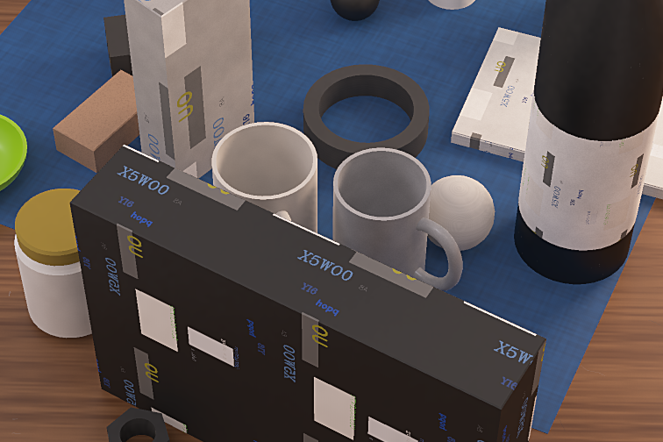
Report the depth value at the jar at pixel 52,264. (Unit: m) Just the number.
1.136
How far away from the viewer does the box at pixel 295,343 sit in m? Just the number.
0.991
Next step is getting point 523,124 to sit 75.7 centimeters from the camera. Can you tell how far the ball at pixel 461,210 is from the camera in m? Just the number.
1.215
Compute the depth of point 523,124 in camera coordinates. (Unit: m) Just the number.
1.328
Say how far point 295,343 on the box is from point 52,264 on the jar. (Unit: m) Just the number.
0.227
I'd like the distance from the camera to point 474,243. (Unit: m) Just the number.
1.231
